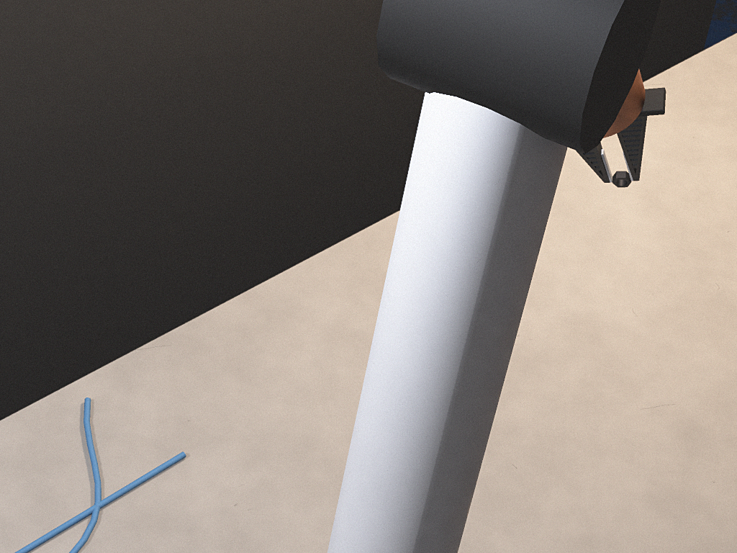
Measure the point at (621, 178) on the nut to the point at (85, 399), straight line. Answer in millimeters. 492 millimeters
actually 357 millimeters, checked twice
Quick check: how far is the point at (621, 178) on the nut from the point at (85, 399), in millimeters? 357 millimeters
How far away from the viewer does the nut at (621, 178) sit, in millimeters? 951 millimeters
